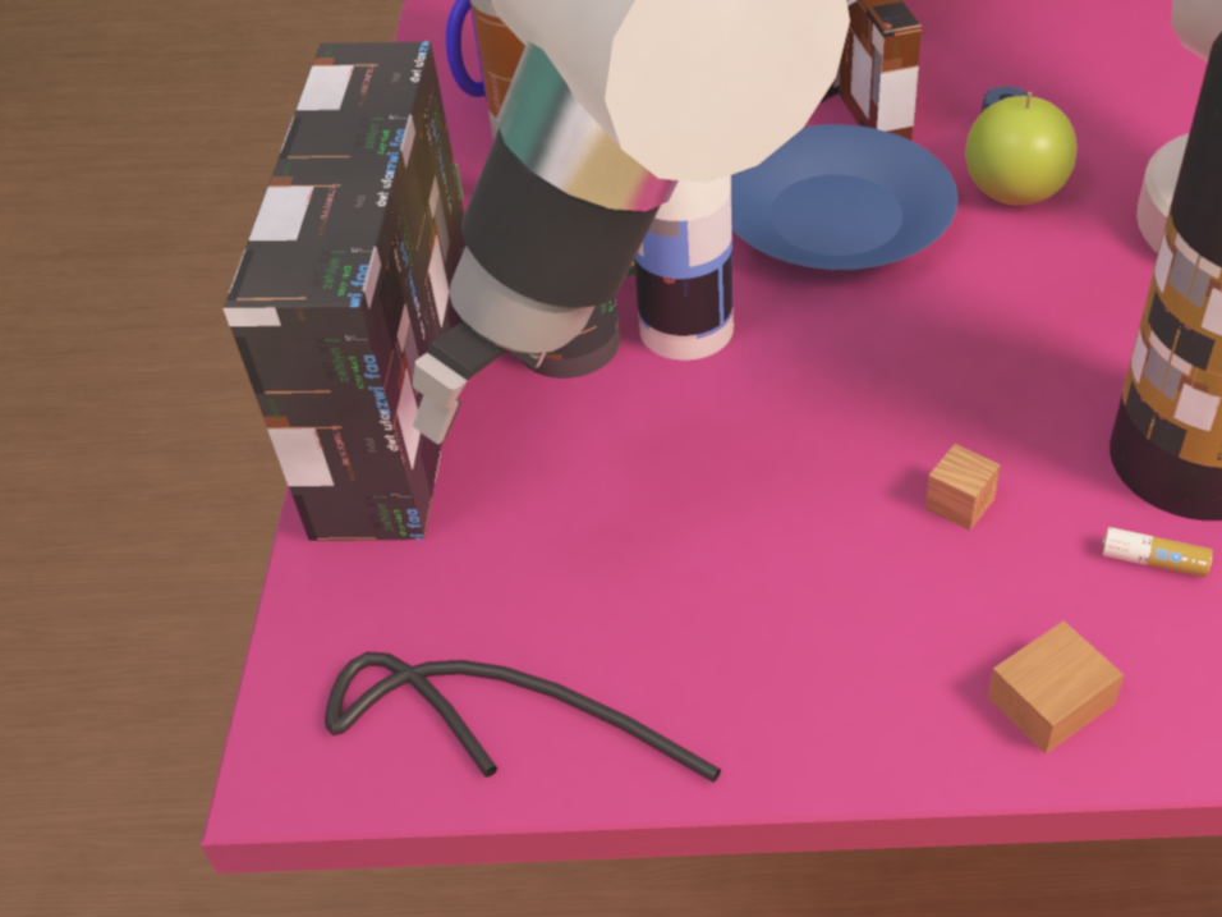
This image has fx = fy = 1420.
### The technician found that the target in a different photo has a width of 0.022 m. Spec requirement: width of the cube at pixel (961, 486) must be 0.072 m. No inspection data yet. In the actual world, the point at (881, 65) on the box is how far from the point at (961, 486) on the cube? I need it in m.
0.322 m.

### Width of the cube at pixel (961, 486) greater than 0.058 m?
No.

